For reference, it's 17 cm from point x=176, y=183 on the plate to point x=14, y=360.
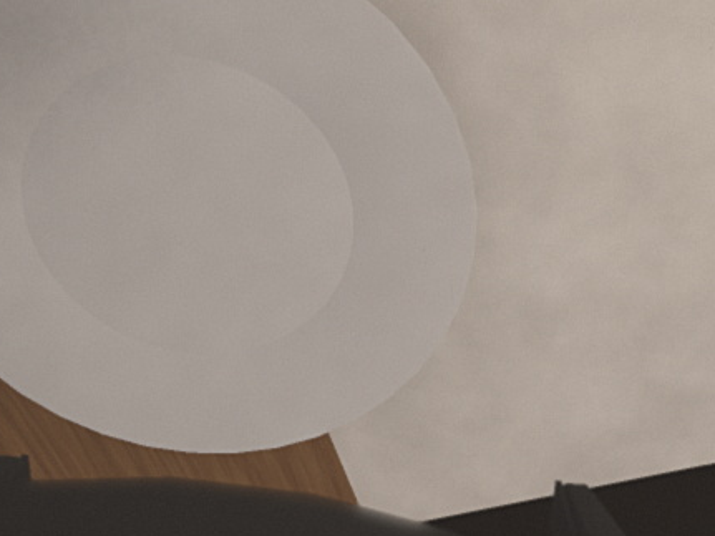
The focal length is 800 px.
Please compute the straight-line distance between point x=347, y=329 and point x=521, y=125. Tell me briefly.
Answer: 17 cm
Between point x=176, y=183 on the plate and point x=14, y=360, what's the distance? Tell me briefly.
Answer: It's 17 cm, as stated.
